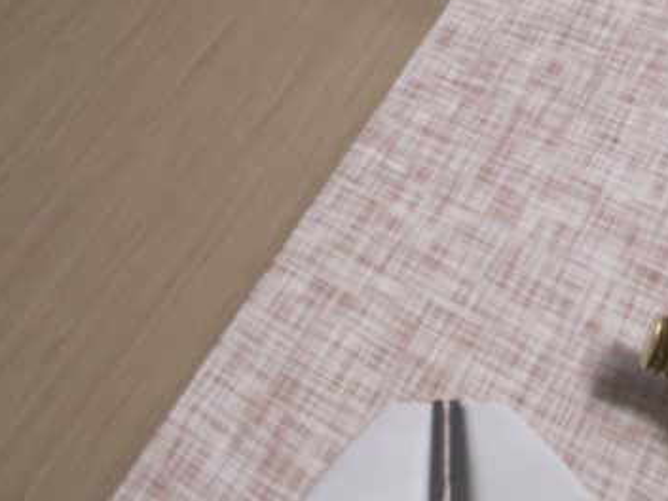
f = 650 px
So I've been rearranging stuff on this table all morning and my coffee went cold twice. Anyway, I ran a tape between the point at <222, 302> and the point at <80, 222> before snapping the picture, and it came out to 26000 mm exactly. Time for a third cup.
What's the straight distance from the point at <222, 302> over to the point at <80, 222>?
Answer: That 26000 mm doesn't fit this picture. I'd estimate 309 mm.
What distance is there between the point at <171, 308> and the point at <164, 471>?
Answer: 891 mm.
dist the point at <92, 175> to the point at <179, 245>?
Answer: 231 mm.
